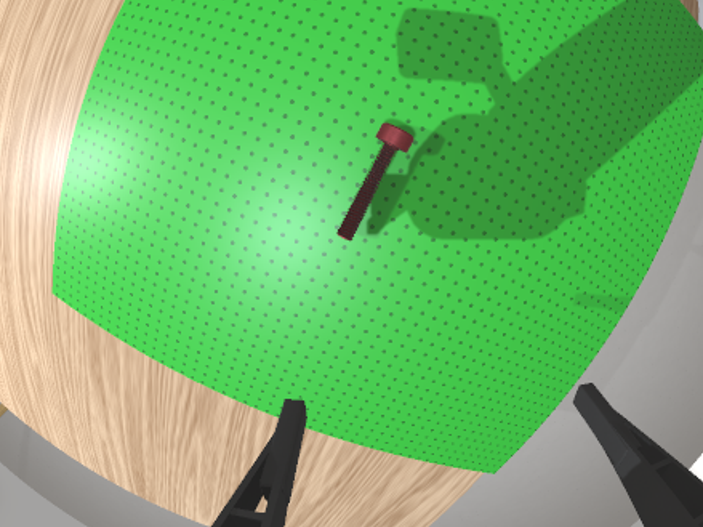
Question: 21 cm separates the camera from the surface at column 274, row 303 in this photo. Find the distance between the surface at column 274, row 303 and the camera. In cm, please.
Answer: 21 cm

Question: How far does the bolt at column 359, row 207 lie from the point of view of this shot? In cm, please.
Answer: about 17.7 cm

